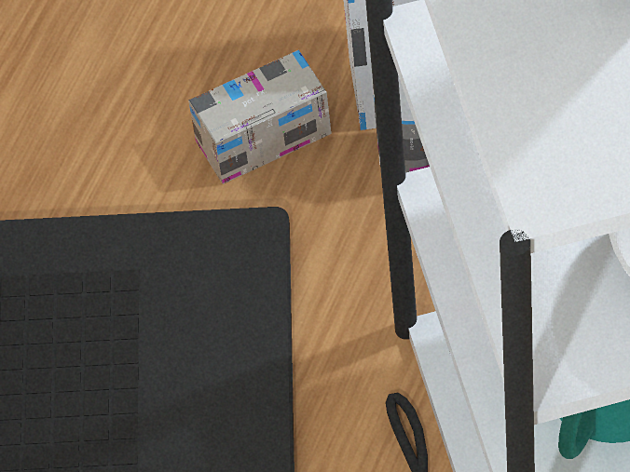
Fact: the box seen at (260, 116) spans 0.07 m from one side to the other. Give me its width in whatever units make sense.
0.07 m.
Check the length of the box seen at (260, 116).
0.11 m.
